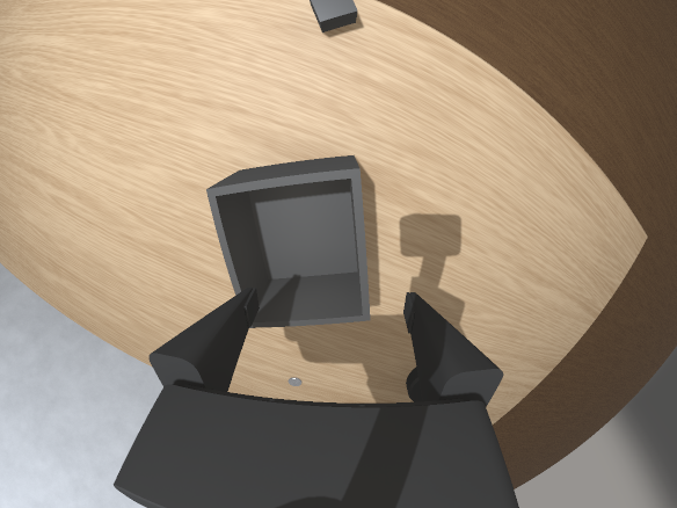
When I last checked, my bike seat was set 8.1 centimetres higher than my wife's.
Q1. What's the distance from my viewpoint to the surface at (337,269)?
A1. 27.8 centimetres.

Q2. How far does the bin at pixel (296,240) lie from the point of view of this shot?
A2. 26.5 centimetres.

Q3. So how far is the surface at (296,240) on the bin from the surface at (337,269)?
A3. 5 centimetres.

